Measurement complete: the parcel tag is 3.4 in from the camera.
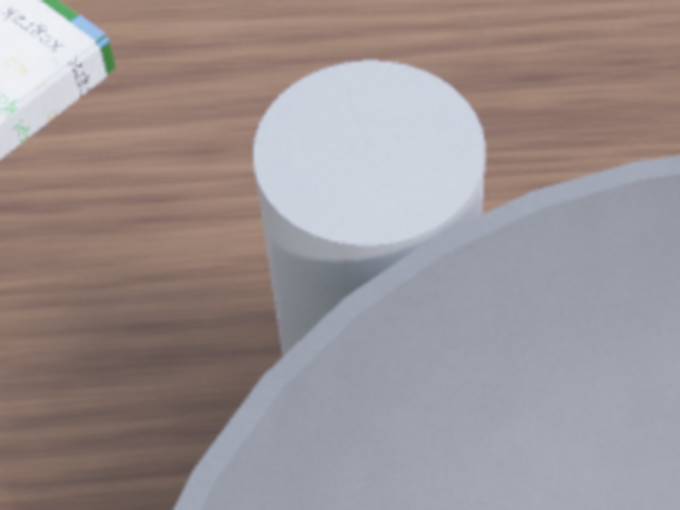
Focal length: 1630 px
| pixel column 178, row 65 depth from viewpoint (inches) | 12.5 |
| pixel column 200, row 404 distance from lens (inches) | 10.9 |
